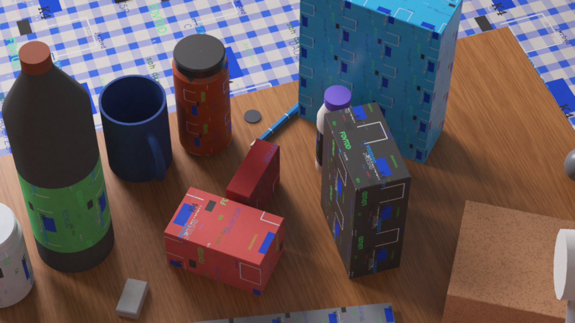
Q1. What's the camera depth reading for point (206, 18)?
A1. 2.91 m, roughly.

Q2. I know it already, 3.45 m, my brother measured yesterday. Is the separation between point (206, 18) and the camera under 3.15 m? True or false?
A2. False

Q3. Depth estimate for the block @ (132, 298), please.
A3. The depth is 1.63 m.

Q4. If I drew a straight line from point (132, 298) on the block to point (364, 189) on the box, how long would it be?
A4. Straight line: 0.34 m.

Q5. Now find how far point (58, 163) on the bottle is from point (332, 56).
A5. It comes to 0.42 m.

